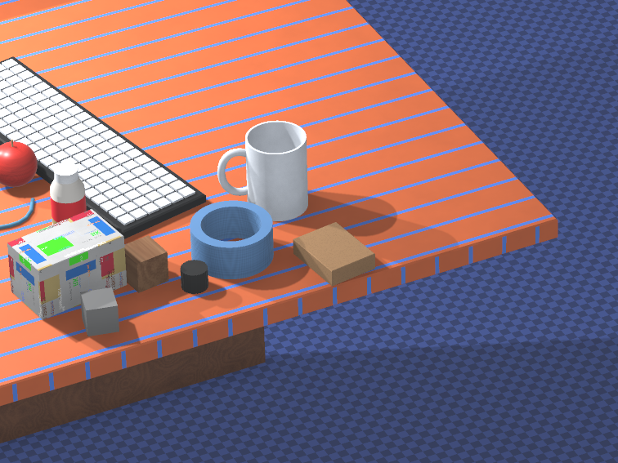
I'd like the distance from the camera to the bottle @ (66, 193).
464 cm
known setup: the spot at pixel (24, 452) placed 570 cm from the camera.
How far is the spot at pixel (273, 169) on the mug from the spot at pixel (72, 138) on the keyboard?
32 cm
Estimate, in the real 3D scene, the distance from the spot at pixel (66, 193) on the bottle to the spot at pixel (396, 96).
53 cm
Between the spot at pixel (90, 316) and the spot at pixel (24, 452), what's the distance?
125 cm
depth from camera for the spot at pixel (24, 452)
570 cm
